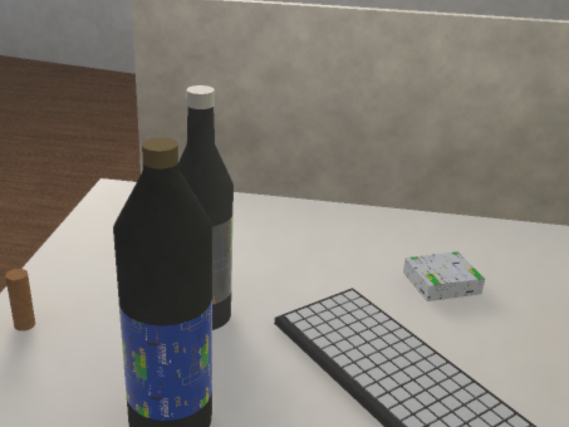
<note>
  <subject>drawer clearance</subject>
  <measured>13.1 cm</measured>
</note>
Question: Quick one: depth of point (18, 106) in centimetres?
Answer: 411.3

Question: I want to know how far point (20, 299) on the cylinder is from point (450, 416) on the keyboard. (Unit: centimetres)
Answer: 51

